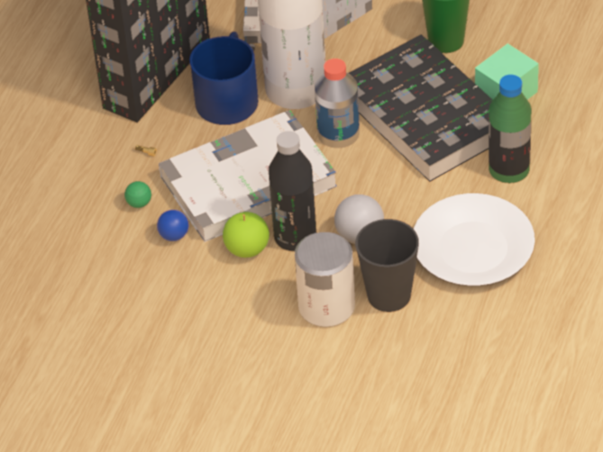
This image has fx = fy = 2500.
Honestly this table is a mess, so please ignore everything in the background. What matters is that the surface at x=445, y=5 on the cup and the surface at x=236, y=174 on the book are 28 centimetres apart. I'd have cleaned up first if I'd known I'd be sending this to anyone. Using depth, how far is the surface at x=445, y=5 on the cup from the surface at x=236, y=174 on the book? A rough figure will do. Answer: According to the information above, 28 centimetres.
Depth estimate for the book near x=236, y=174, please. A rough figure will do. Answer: The depth is 246 centimetres.
